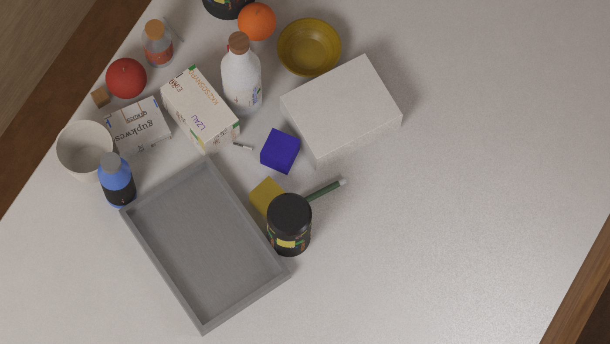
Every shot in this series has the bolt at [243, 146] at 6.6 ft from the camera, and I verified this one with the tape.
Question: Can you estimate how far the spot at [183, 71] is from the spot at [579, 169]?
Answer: Approximately 1.9 ft

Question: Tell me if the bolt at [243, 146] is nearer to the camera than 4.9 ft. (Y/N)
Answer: N

